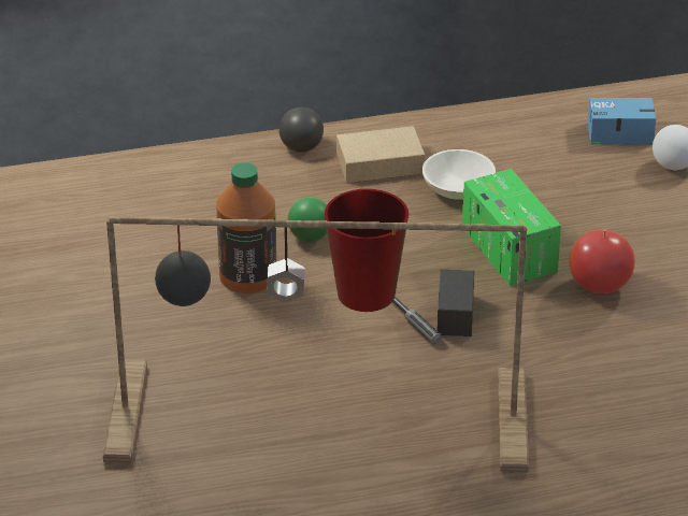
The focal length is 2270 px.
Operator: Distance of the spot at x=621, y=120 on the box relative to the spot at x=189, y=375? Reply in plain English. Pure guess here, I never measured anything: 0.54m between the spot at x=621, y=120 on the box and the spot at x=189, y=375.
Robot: Around 0.69m, point to point.
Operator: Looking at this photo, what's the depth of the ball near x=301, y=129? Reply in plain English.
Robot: I'd estimate 2.84m.
